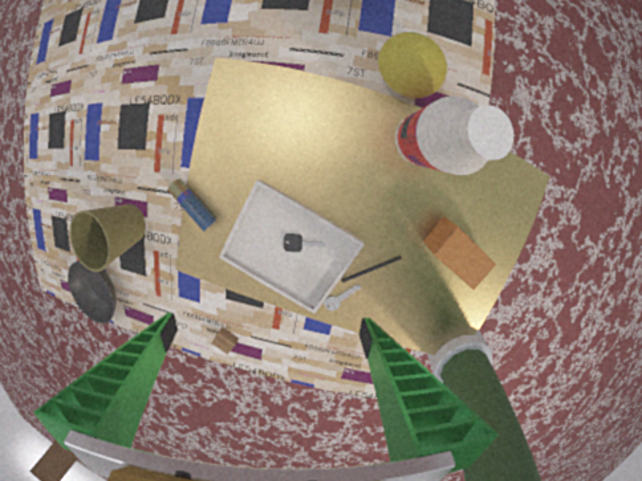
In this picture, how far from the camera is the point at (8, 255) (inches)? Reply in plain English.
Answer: In camera coordinates, the point at (8, 255) has a depth of 46.1 in.
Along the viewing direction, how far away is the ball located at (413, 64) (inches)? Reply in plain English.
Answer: The distance between the lens and the ball located at (413, 64) is 8.2 in.
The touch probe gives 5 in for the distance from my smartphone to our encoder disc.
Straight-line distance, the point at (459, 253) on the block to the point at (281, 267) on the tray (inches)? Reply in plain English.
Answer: The direct distance between the point at (459, 253) on the block and the point at (281, 267) on the tray works out to 7.9 in.
